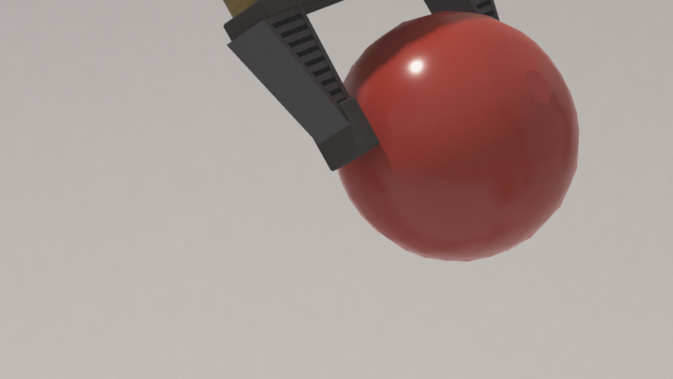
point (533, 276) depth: 2.303 meters.
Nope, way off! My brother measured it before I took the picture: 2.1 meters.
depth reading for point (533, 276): 2.1 meters.
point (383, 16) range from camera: 2.755 meters.
